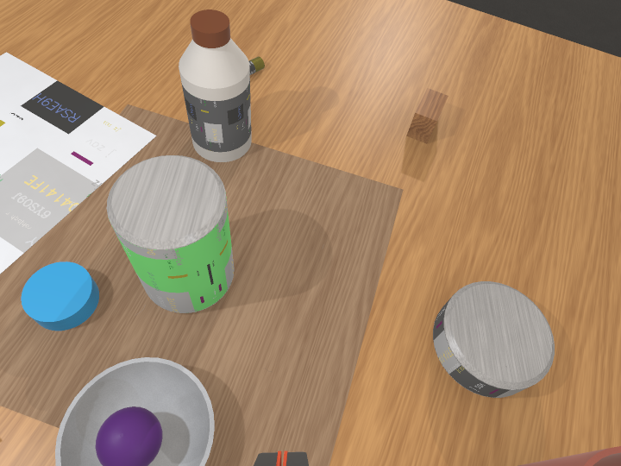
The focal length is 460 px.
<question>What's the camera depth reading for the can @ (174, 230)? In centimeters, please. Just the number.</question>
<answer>27.6</answer>
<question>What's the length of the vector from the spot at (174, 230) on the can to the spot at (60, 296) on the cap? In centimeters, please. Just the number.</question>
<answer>13.3</answer>
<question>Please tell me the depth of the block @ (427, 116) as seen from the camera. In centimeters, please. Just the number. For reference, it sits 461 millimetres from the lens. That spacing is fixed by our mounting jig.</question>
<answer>46.1</answer>
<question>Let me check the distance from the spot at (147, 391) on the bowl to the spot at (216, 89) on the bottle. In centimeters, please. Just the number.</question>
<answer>23.7</answer>
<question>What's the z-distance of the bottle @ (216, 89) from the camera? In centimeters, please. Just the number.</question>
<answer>37.1</answer>
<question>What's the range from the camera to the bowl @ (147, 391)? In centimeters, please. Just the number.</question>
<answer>32.5</answer>
